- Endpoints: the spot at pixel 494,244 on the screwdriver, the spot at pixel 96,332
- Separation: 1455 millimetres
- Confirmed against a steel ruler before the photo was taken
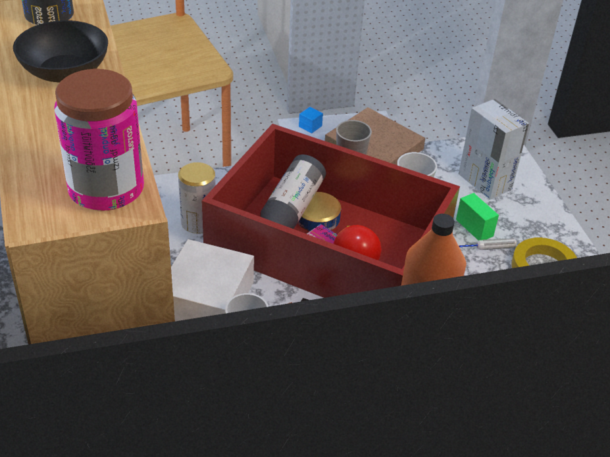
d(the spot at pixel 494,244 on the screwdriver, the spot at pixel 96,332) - 1455 millimetres
